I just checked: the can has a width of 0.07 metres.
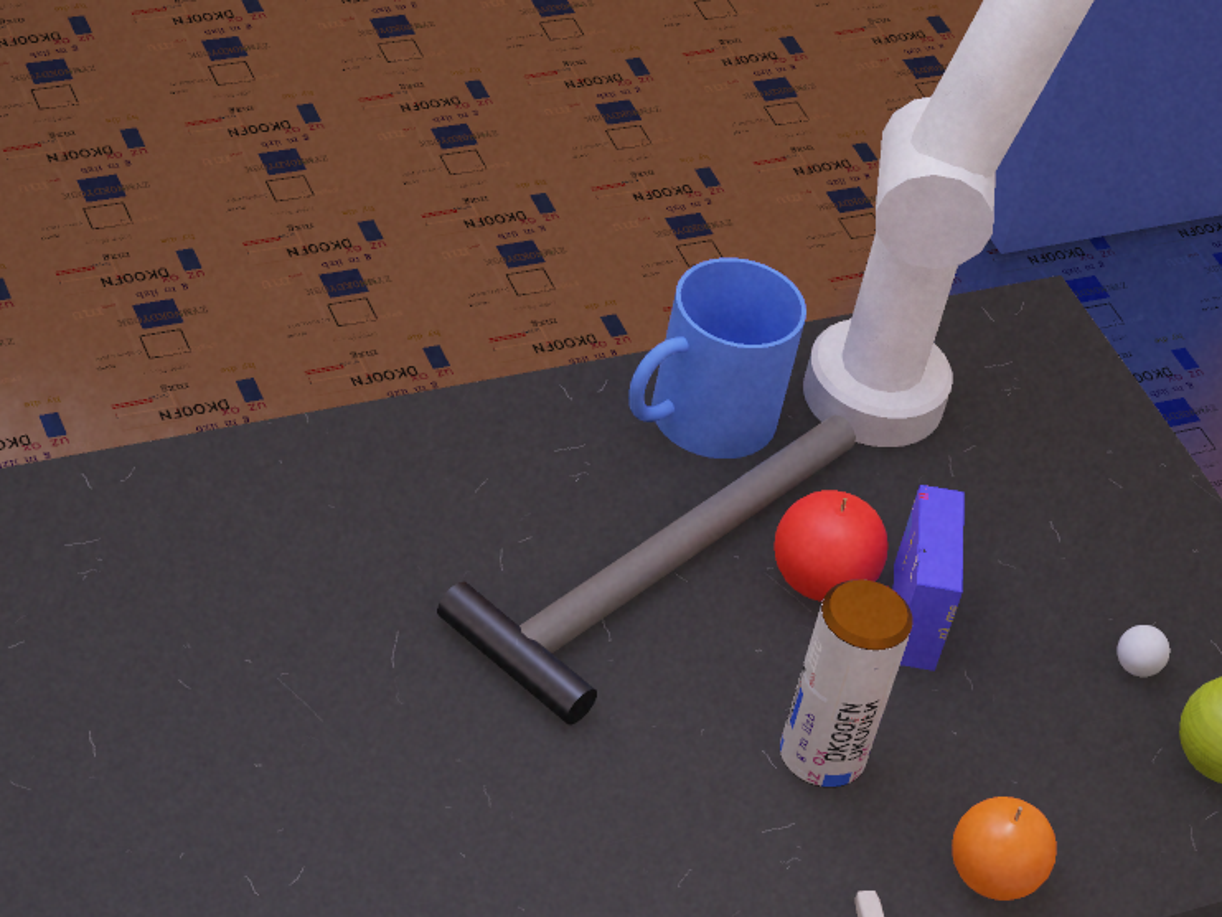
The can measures 0.07 metres across.
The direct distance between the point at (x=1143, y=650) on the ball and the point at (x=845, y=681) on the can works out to 0.34 metres.
